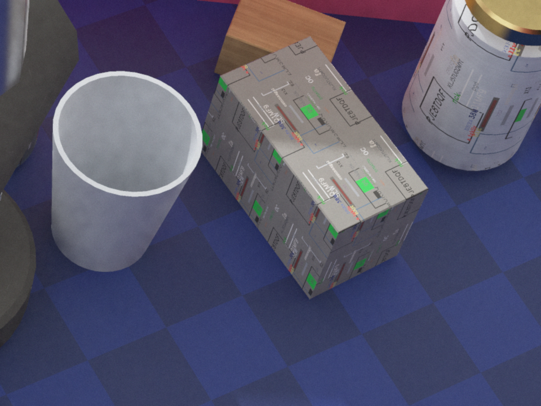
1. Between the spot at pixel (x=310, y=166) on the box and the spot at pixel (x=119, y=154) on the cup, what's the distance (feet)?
approximately 0.4 feet
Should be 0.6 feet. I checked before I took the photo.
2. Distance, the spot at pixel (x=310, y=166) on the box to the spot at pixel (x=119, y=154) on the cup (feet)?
0.6 feet
